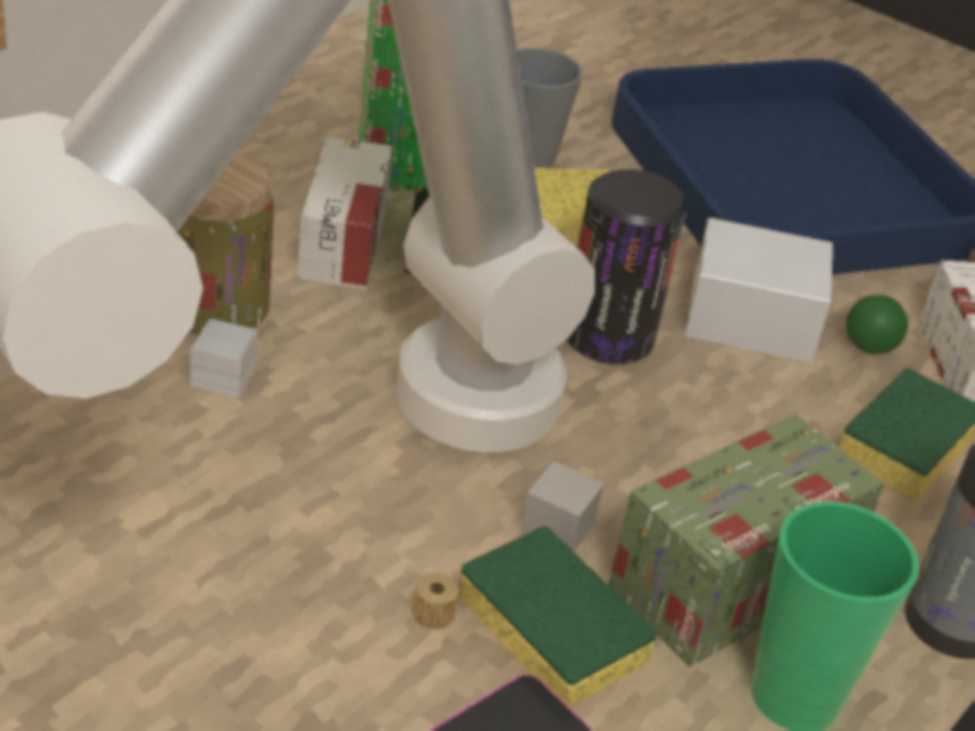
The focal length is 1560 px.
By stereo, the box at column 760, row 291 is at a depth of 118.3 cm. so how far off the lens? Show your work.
Distance from the camera ≈ 118.3 cm (given)
There's nothing to calculate: the depth is 118.3 cm.
